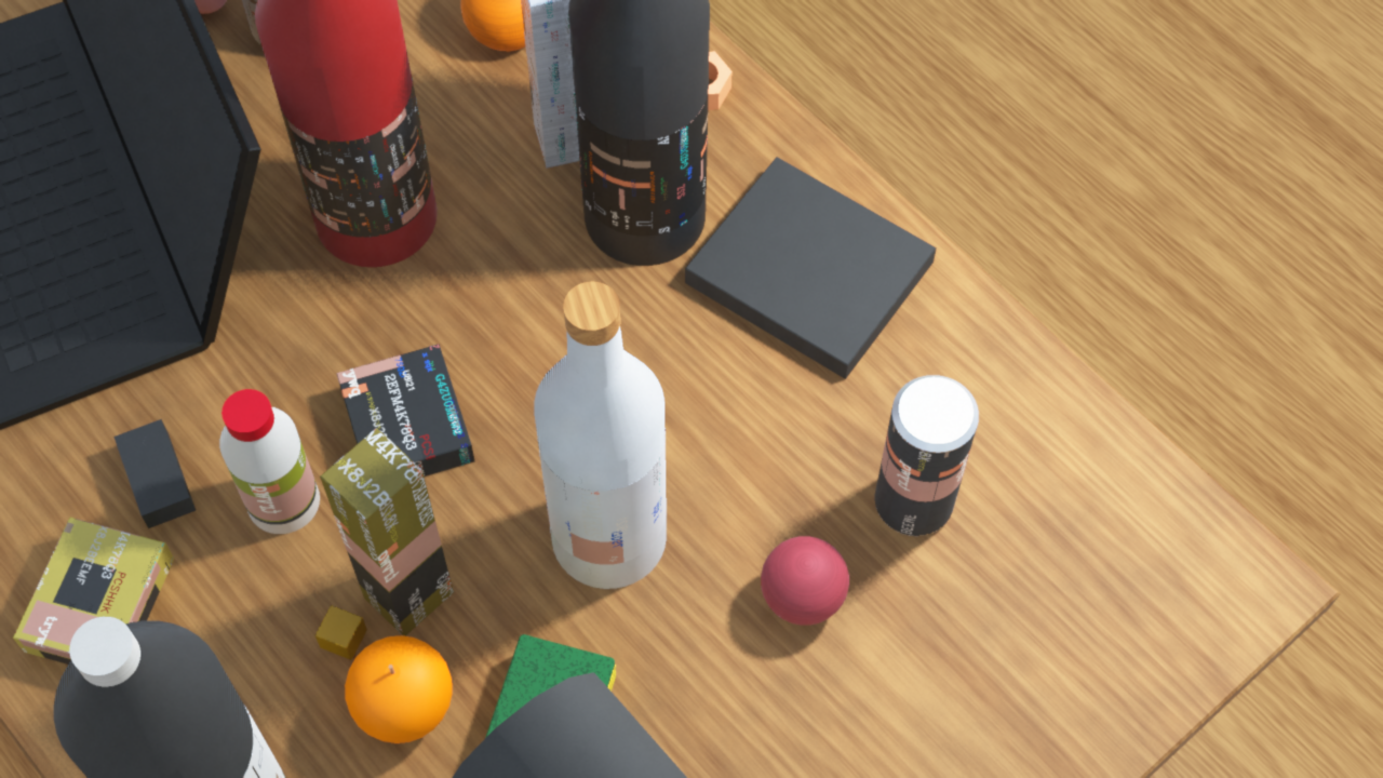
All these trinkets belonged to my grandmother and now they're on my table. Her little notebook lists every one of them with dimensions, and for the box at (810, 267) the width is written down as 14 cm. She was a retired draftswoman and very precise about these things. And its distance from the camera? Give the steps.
Physical size = 14.0 cm (from the question)
Edge pixels: (728, 216), (893, 315)
Size in the image = sqrt((893 - 728)**2 + (315 - 216)**2) = 192 px
Focal length ~ 2020 px
Depth = focal length * physical size / size in the image = 2020 * 14.0 / 192 = 147.3 cm
